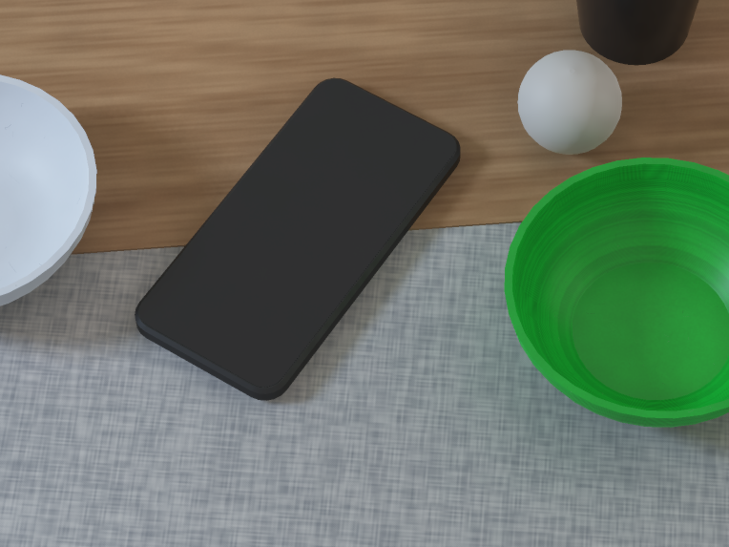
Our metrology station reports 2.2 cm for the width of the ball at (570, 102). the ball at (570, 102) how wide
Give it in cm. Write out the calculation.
True size ~ 2.2 cm, as given
No estimate is needed, so the answer is 2.2 cm.
